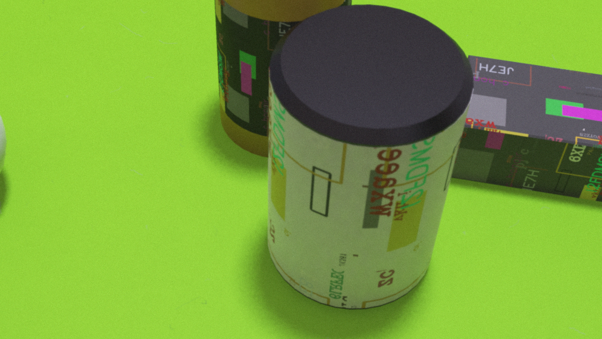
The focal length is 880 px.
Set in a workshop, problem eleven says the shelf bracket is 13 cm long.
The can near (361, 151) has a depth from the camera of 29.7 cm.
